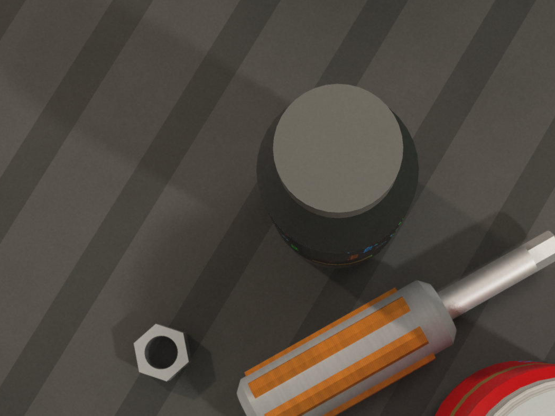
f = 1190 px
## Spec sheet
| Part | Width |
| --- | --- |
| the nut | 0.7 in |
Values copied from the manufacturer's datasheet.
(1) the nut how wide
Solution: 0.7 in
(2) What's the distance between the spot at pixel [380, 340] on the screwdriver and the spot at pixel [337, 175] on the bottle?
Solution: 4.3 in
